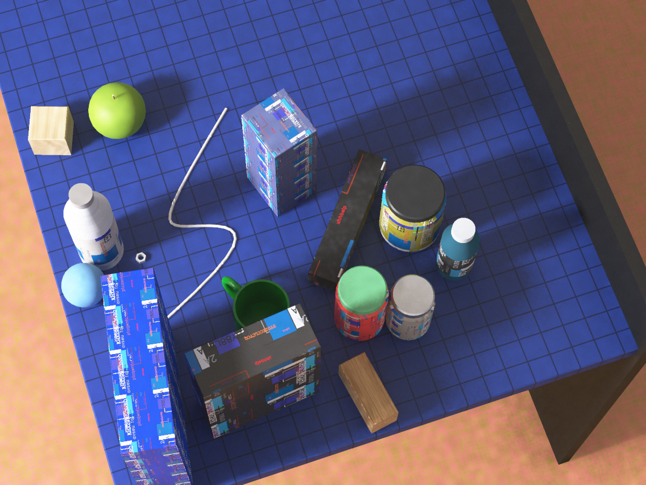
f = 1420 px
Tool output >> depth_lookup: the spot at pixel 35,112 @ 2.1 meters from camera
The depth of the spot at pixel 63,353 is 2.77 meters.
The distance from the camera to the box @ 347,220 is 2.06 meters.
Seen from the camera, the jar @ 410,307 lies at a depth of 1.94 meters.
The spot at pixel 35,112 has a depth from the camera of 2.1 meters.
